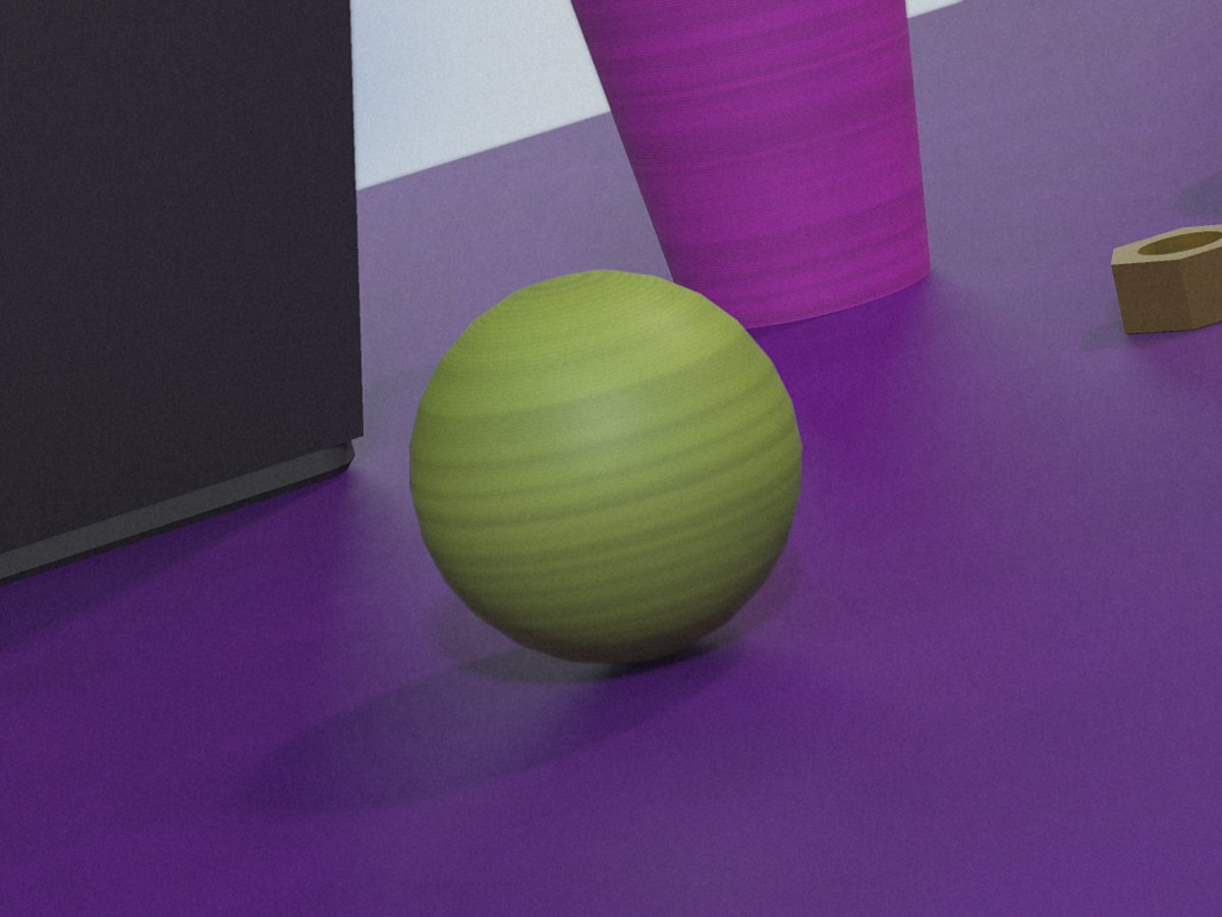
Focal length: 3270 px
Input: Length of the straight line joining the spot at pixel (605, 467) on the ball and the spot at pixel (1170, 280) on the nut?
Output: roughly 18.7 cm
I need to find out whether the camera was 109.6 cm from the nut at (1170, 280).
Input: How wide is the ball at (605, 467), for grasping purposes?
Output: 5.5 cm or so.
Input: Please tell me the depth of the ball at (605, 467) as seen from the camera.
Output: The ball at (605, 467) sits about 44.4 cm away.
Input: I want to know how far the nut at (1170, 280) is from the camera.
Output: Somewhere near 59.7 cm.
